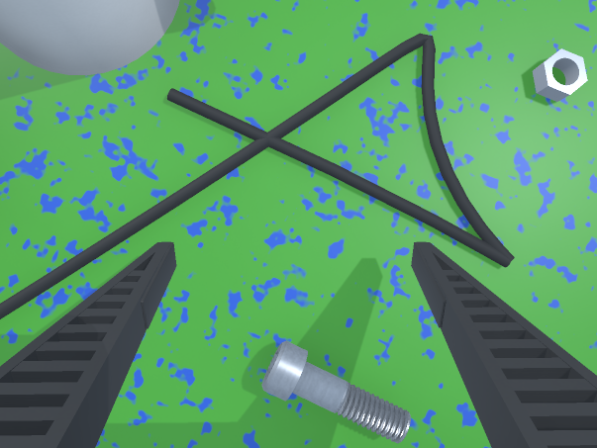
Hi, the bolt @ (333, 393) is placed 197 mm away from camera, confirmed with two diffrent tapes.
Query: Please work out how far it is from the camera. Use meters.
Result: 0.197 metres
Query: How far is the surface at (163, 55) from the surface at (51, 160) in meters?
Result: 0.072 metres
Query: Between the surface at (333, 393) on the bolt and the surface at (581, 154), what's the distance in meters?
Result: 0.168 metres
